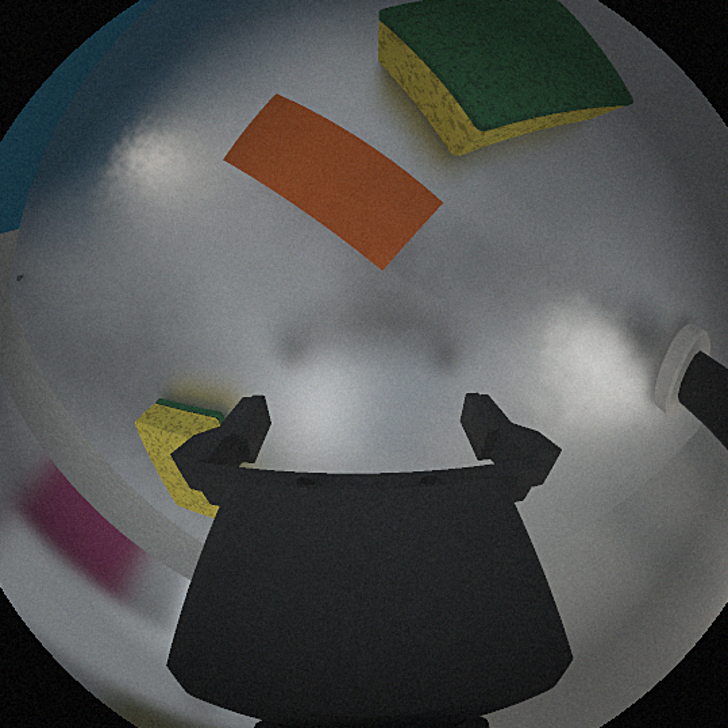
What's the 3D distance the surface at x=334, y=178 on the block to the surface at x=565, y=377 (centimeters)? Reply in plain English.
The distance is about 16.6 centimeters.

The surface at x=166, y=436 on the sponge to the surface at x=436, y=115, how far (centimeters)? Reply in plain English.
approx 21.5 centimeters

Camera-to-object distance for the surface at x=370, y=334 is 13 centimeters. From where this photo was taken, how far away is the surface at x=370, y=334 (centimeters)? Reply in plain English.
That's 13 centimeters.

